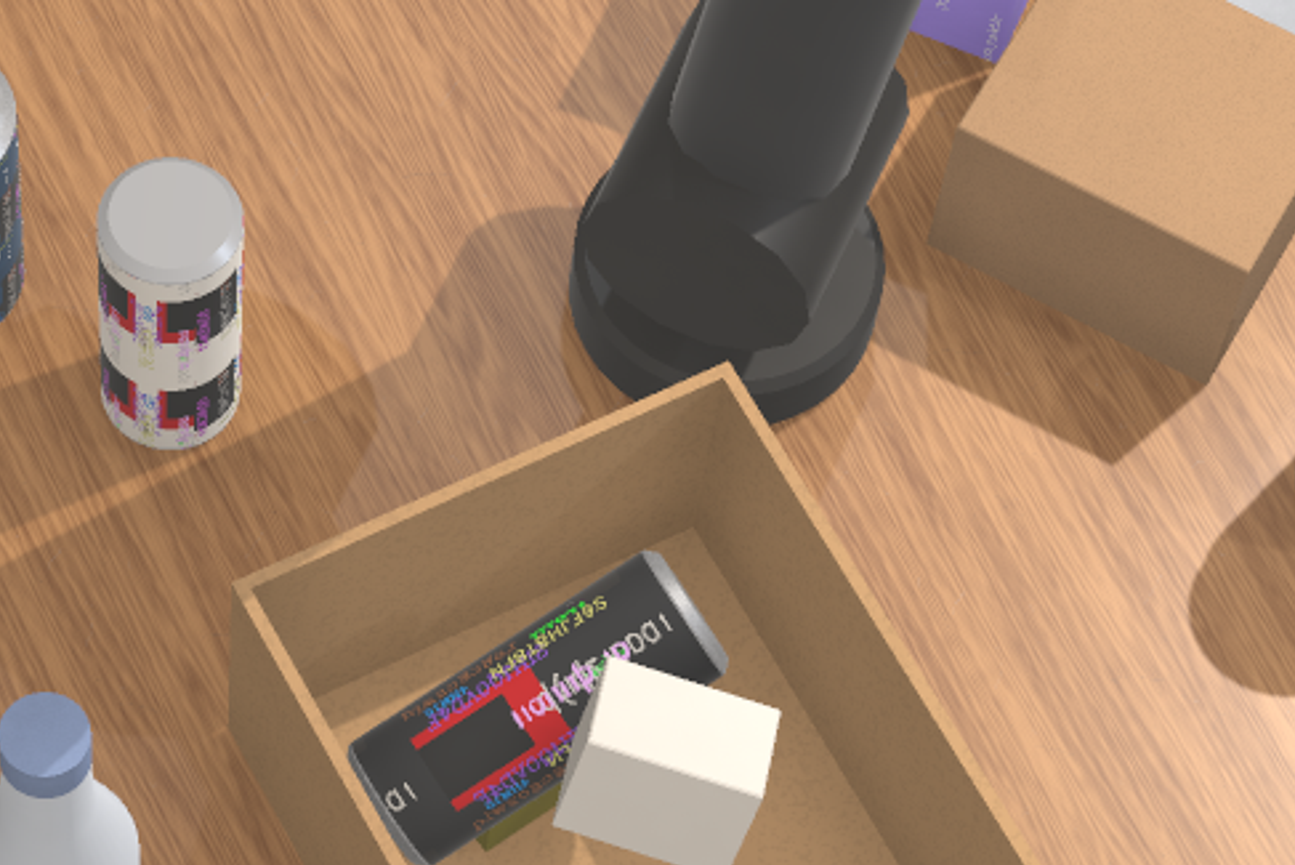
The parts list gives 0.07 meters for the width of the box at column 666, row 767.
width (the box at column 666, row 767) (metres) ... 0.07
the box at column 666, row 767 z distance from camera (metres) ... 1.83
